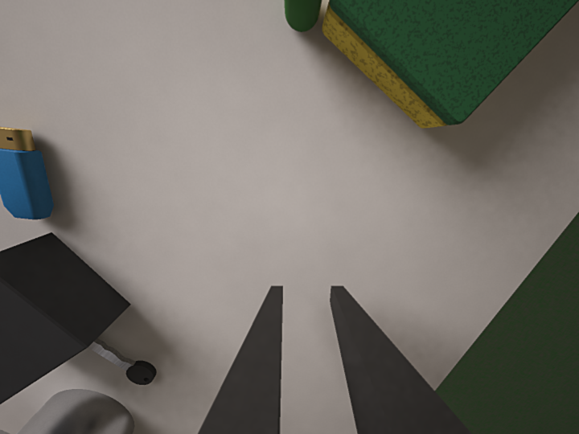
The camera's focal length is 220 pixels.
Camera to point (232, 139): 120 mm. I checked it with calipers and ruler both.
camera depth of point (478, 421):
1653 mm
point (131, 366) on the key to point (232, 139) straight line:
186 mm
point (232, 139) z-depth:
120 mm
